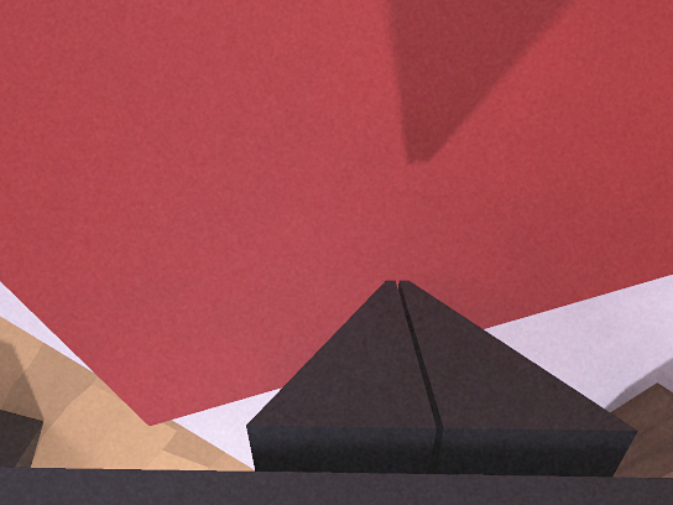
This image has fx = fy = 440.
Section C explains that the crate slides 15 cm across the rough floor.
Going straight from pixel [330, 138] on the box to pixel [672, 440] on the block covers 20 cm.
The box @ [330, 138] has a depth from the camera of 10 cm.
